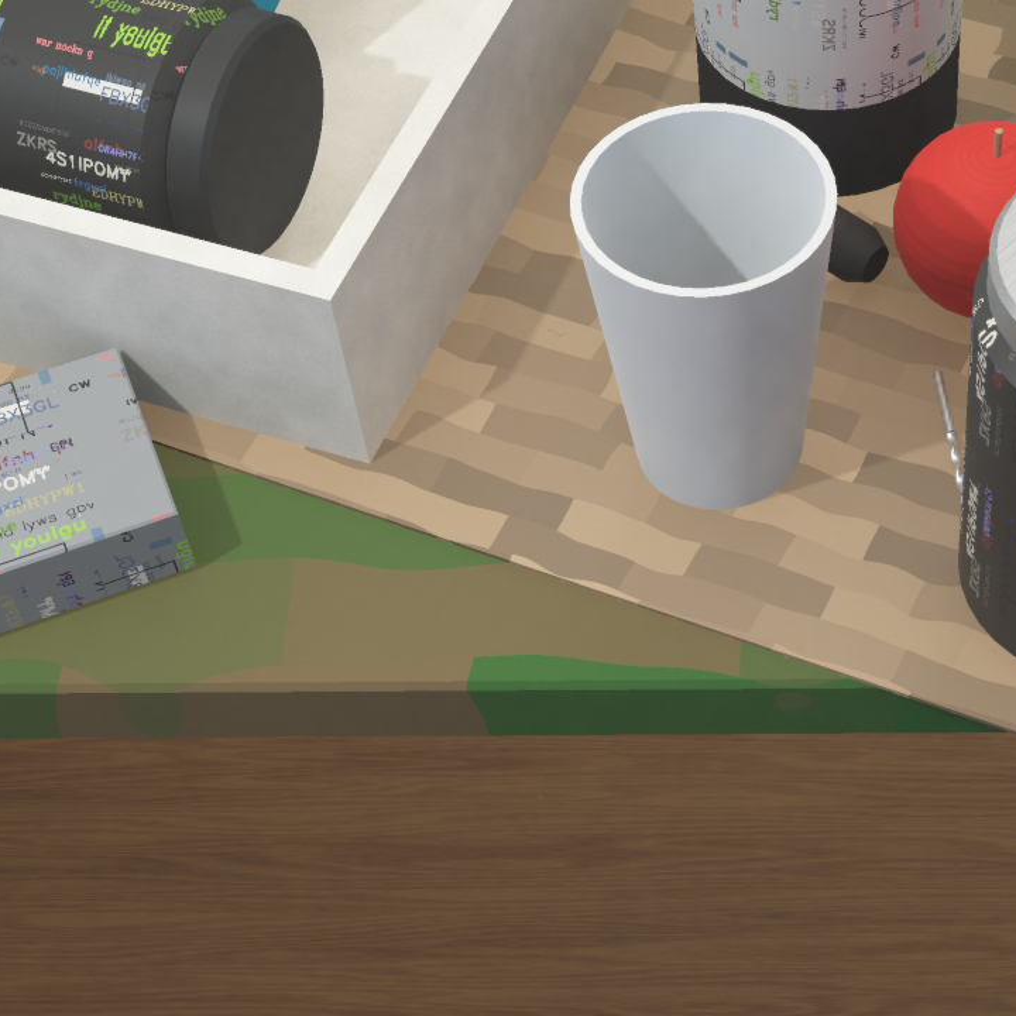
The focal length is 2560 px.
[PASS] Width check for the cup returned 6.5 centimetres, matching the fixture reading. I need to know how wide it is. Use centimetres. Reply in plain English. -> The cup measures 6.5 cm across.
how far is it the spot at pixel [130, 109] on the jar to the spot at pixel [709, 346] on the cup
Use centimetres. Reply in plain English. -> The 3D distance between the spot at pixel [130, 109] on the jar and the spot at pixel [709, 346] on the cup comes to 20.5 cm.
